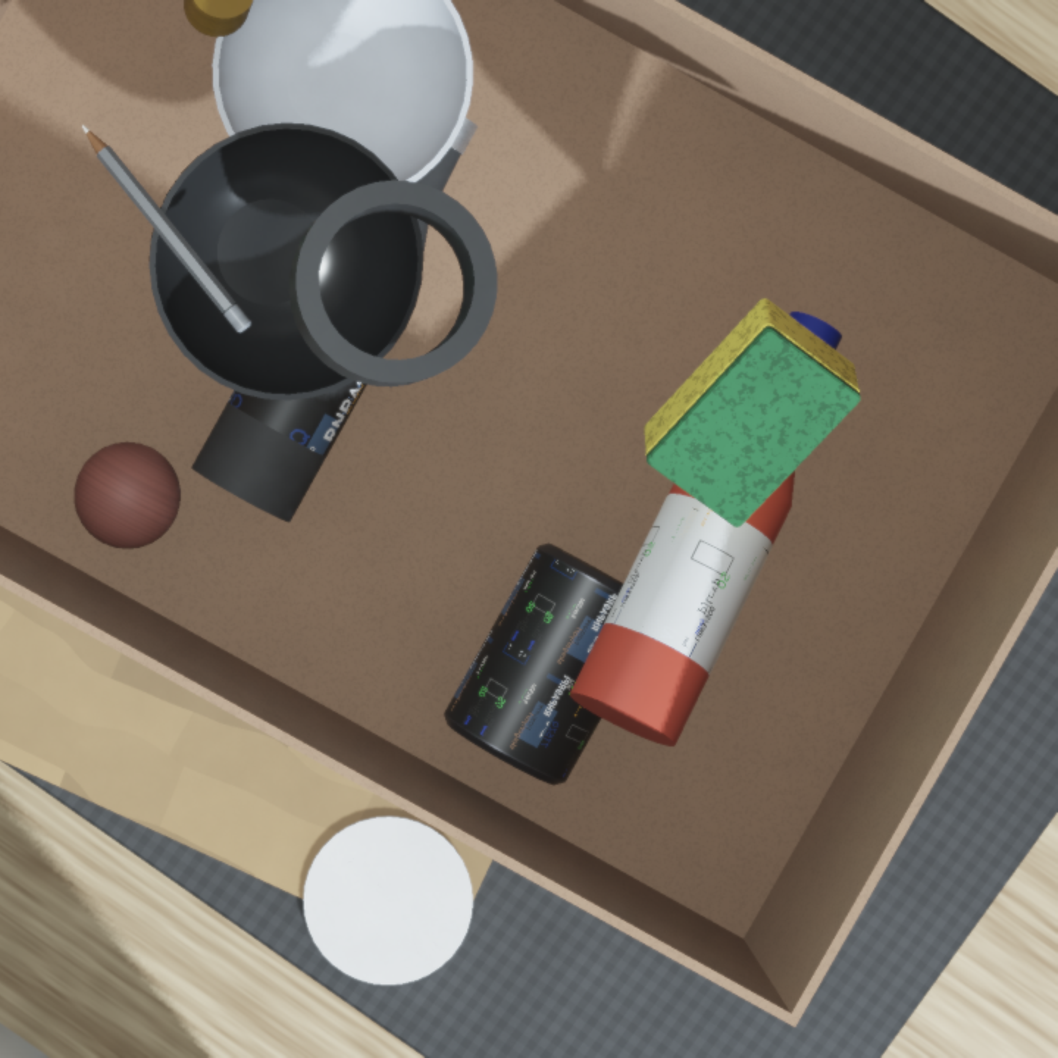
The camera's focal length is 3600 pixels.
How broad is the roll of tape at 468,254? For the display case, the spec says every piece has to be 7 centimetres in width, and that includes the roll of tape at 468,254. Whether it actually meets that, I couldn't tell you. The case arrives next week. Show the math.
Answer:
Distance ≈ 175.3 cm
Edges: (320, 358), (467, 210)
Apparent span = √((467 − 320)² + (358 − 210)²) = 209 px
Actual span = distance × apparent span / focal length = 175.3 × 209 / 3600 = 10.2 cm
